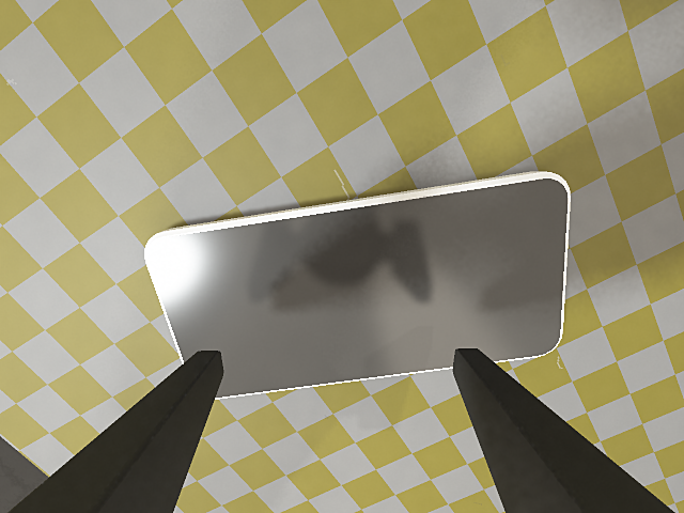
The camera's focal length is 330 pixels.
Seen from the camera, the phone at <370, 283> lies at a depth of 12 centimeters.
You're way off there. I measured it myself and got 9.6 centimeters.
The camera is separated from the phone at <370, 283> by 9.6 centimeters.
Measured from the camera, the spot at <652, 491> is 13.1 centimeters away.
